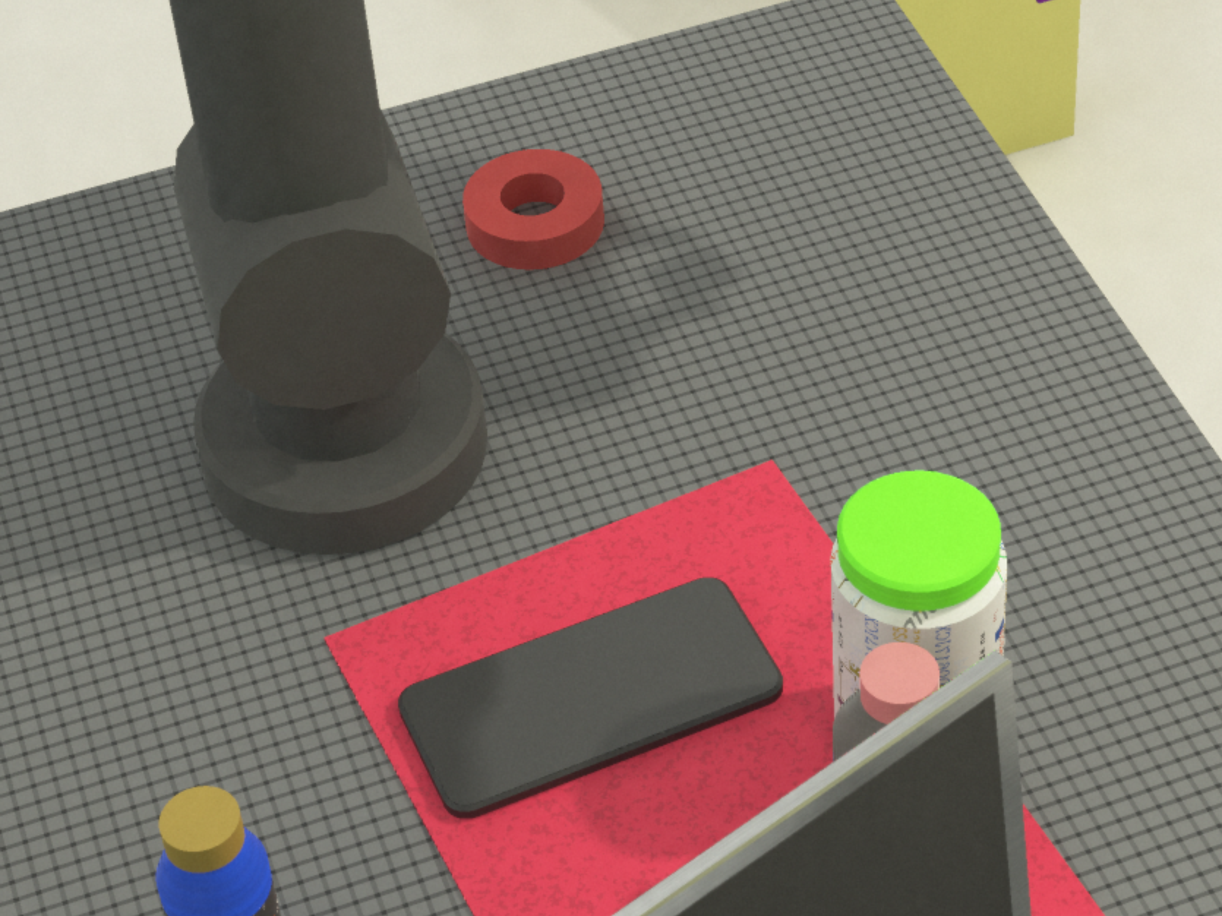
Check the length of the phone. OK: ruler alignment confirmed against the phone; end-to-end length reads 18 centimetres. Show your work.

Actual size: about 18.0 cm (given)
There's nothing to calculate: the length is 18.0 cm.
